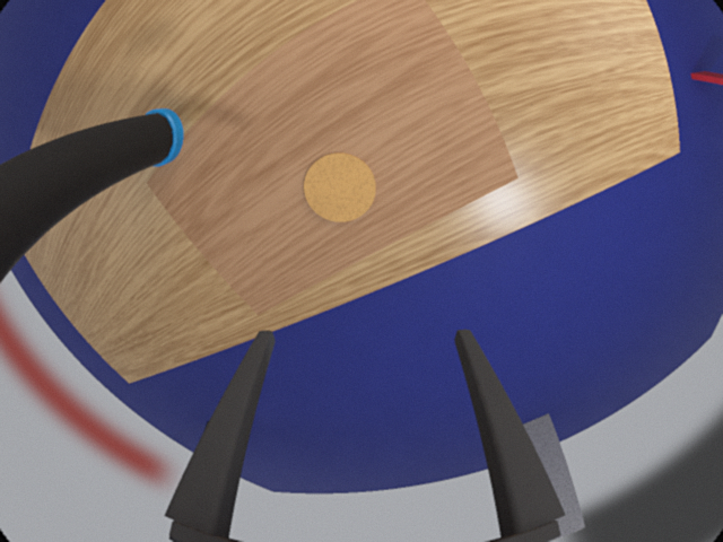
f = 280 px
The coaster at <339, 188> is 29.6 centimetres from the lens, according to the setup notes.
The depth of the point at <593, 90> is 20.5 centimetres.
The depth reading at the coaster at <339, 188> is 29.6 centimetres.
